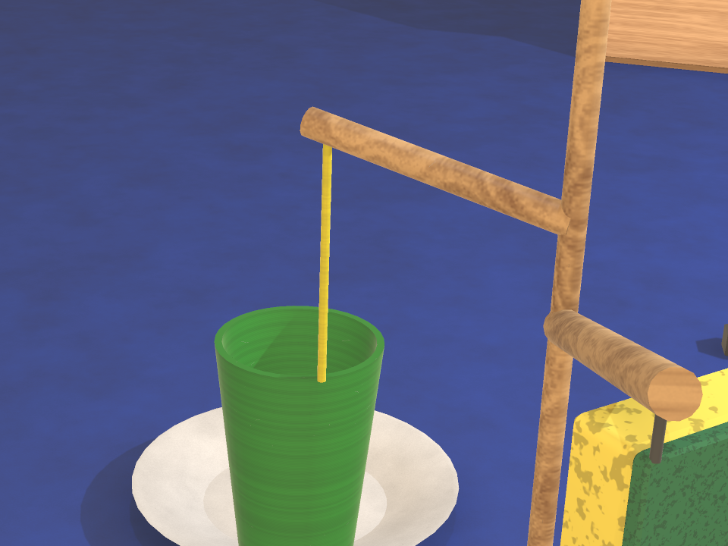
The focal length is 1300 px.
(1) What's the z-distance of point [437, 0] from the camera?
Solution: approx. 2238 millimetres
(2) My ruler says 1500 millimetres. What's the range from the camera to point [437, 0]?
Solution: 1500 millimetres
